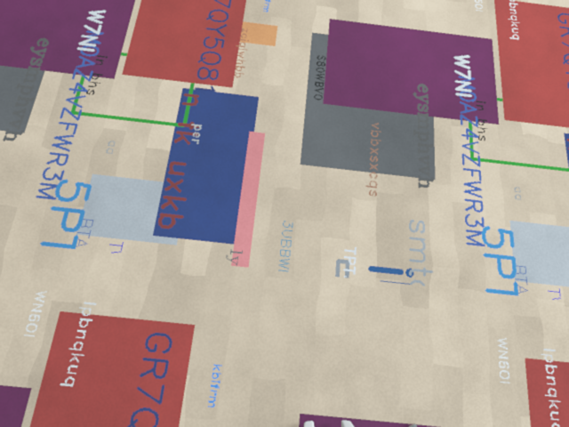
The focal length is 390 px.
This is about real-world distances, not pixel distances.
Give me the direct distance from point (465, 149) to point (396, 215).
2.1 inches.
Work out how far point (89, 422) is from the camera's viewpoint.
6 inches.
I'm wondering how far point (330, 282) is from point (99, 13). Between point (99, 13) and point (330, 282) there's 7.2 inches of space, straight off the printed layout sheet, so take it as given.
7.2 inches.
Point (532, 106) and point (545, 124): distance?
0.5 inches.
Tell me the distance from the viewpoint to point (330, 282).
6.8 inches.
